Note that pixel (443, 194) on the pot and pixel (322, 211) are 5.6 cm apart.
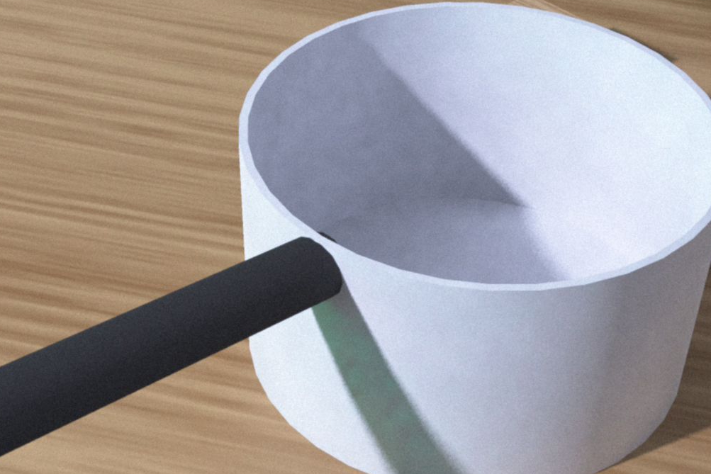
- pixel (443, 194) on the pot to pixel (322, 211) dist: 5.6 cm
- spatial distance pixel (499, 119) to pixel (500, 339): 16.8 cm
